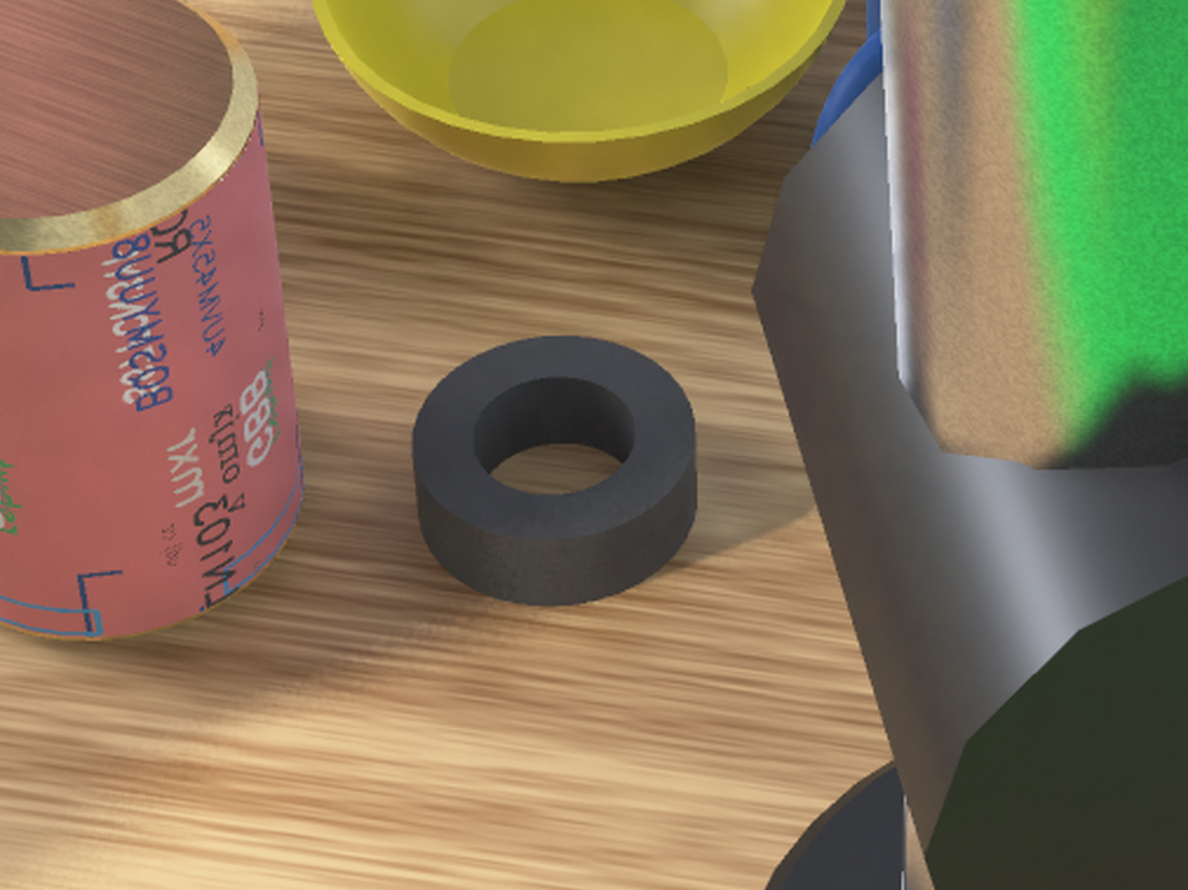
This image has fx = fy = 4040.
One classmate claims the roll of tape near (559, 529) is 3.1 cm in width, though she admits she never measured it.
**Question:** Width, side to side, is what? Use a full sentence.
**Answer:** In reality, the roll of tape near (559, 529) is 5.5 cm wide.

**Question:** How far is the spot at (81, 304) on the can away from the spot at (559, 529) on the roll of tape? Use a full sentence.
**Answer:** The spot at (81, 304) on the can and the spot at (559, 529) on the roll of tape are 11 cm apart.

